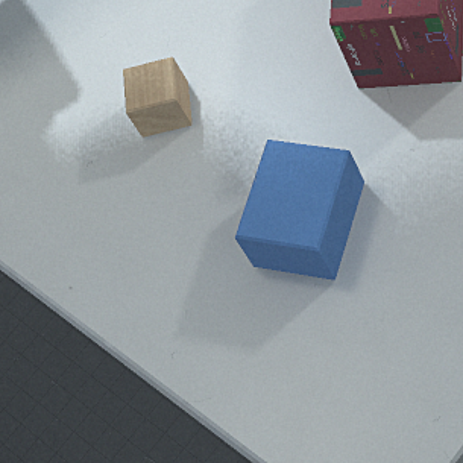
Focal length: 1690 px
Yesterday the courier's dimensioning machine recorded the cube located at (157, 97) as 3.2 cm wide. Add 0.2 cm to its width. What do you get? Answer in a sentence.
It works out to 3.4 cm.
